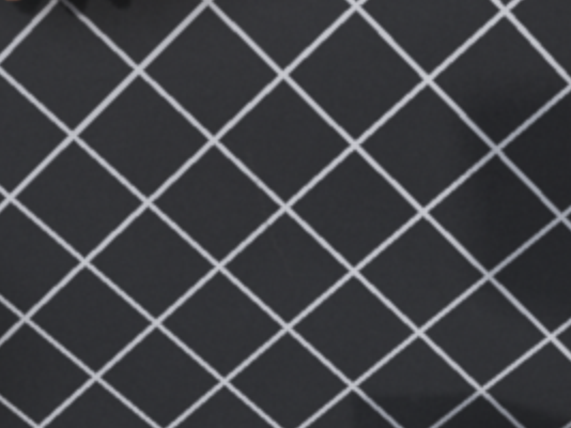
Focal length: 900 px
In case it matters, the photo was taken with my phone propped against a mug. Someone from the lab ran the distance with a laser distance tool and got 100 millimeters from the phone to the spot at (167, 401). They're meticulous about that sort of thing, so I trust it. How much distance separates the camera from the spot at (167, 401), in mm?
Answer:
100 millimeters
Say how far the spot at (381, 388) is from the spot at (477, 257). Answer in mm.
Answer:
18 millimeters
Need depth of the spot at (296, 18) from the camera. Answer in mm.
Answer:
80 millimeters
